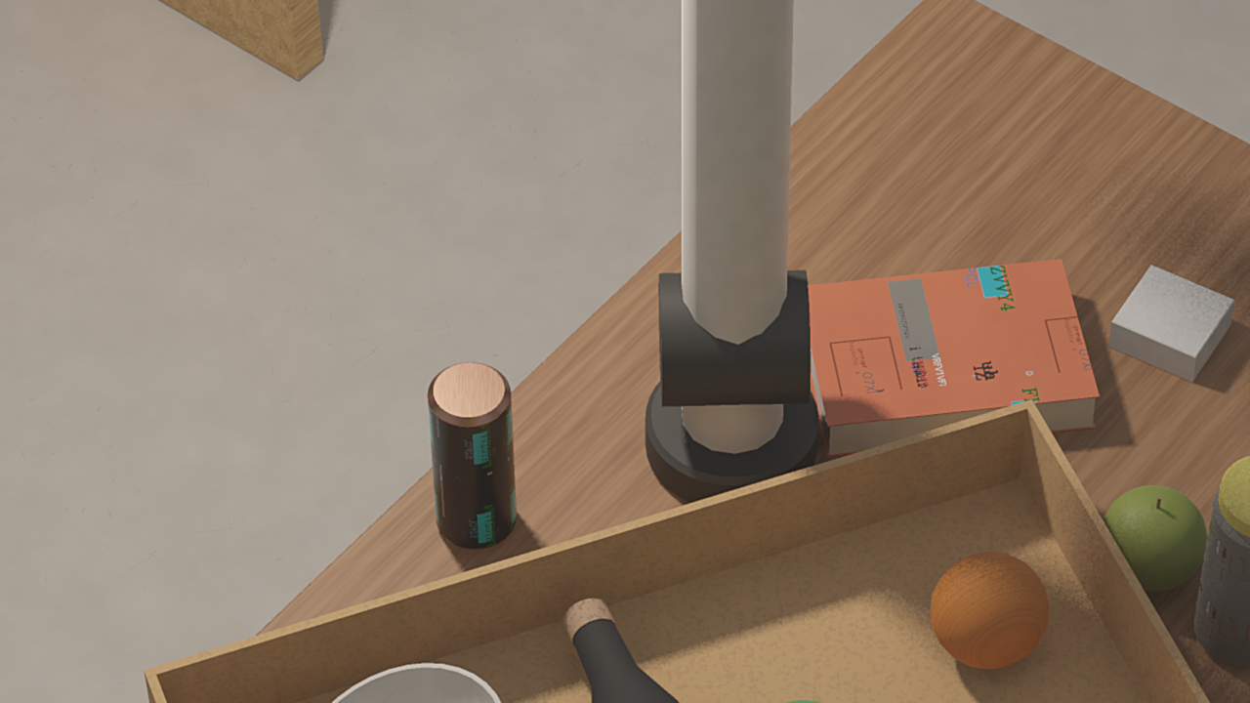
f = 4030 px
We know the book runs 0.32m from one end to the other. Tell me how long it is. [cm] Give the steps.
Actual size ≈ 32.0 cm, as given
There's nothing to calculate: the length is 32.0 cm.
